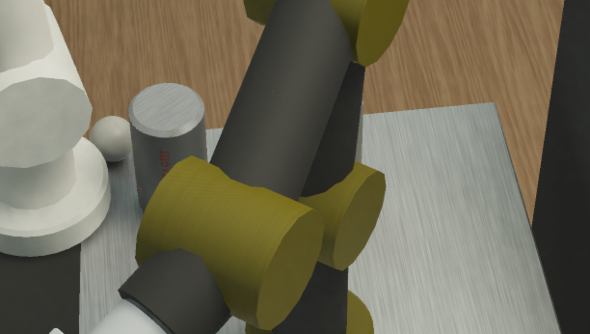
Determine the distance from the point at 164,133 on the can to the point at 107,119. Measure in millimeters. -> 137
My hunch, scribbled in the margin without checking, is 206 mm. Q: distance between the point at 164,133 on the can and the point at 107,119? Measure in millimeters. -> 137
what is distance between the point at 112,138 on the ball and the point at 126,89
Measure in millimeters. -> 1143
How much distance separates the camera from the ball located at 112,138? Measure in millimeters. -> 1569
